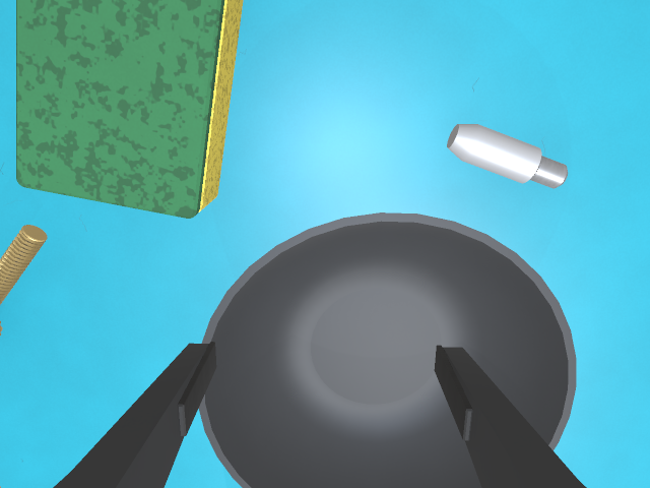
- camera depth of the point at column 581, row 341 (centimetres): 21.2
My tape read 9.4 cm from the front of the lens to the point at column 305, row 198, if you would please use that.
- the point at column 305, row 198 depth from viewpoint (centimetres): 9.4
